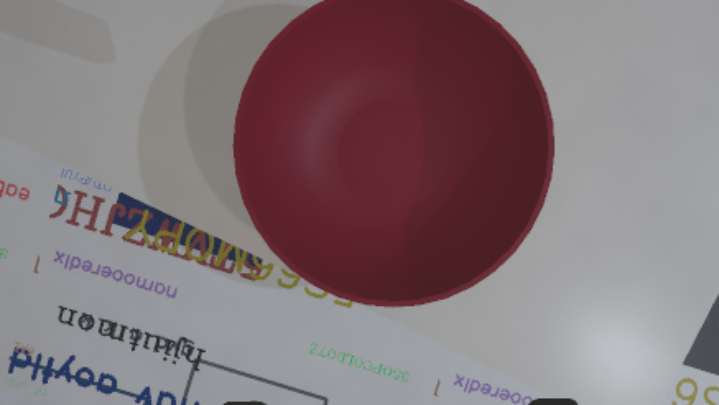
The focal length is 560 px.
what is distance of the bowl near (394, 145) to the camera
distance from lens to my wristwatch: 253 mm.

318 mm

